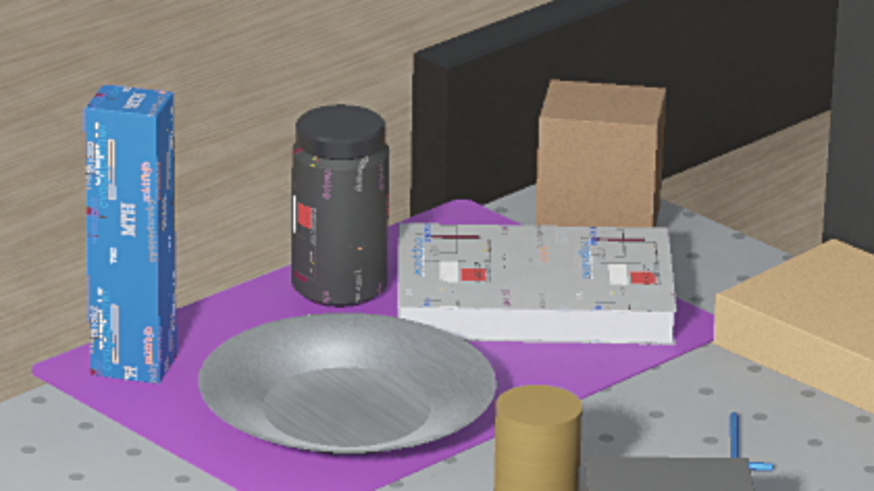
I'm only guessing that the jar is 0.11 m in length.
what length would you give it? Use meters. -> 0.13
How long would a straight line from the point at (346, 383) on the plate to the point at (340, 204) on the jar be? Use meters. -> 0.13
